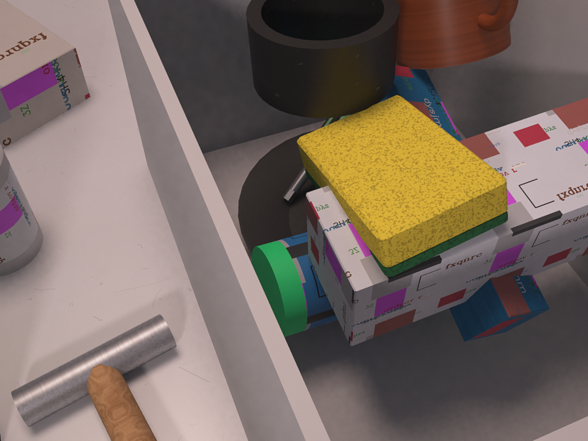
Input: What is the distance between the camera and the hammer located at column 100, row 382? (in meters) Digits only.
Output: 0.434
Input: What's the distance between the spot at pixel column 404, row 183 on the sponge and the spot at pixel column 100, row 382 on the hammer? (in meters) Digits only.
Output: 0.247
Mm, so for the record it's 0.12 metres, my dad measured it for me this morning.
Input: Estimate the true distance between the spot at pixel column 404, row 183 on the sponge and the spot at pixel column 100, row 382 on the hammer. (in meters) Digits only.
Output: 0.12
